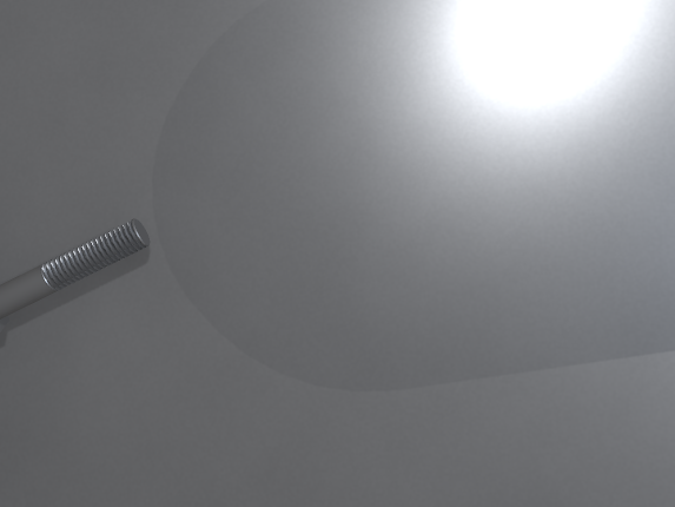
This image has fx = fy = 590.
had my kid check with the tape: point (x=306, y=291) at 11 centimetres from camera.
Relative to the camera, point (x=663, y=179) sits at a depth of 11 centimetres.
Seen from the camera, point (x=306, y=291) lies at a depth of 11 centimetres.
